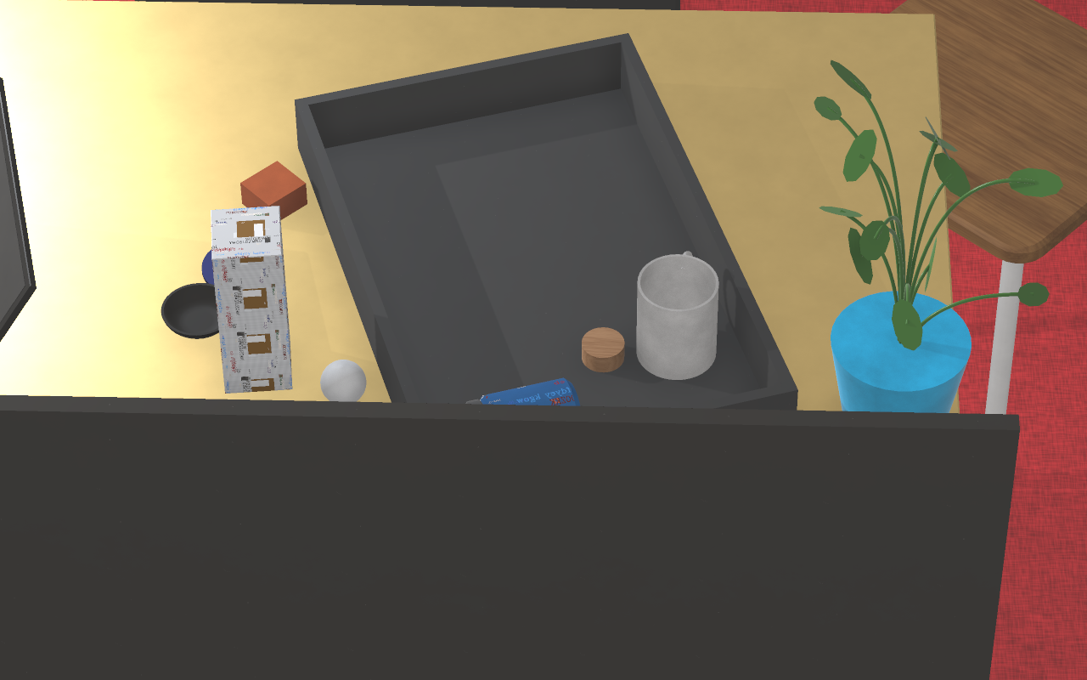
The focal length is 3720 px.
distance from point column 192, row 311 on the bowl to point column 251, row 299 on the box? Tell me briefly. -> ~0.2 metres
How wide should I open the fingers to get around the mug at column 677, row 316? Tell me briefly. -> 0.09 metres, roughly.
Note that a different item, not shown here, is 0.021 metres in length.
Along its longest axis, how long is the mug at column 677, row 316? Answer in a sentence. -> It measures roughly 0.14 metres.
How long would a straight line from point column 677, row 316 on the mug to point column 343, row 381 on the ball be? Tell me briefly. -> Looks like 0.36 metres.
